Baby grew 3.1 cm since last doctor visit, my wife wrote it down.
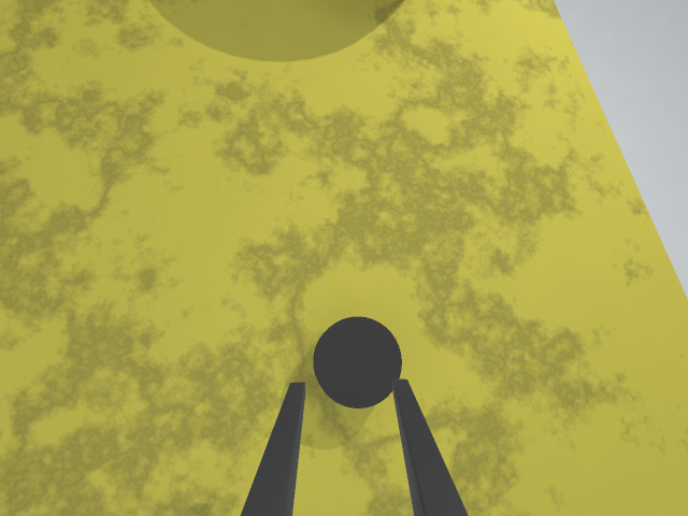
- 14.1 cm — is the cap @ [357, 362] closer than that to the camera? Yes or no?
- no
